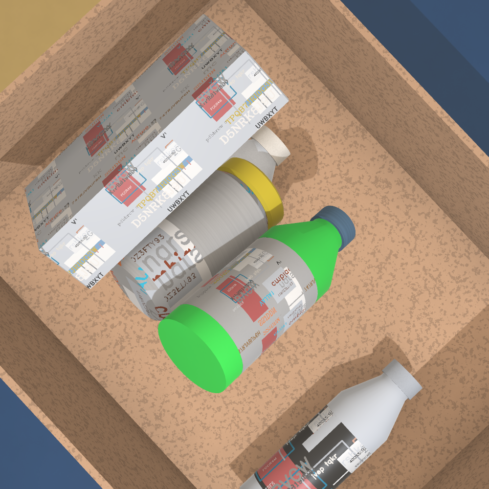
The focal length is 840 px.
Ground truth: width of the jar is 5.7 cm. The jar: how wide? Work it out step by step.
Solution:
True size = 5.7 cm, as given
Answer: 5.7 cm
